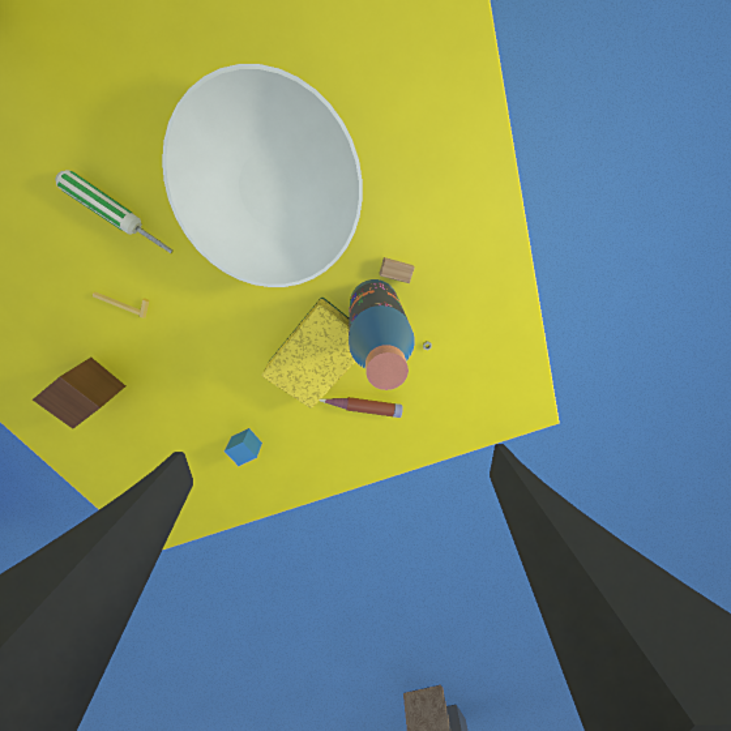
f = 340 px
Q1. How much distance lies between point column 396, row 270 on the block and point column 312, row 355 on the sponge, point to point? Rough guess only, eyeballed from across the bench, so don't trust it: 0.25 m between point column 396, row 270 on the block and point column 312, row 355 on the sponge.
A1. 0.129 m

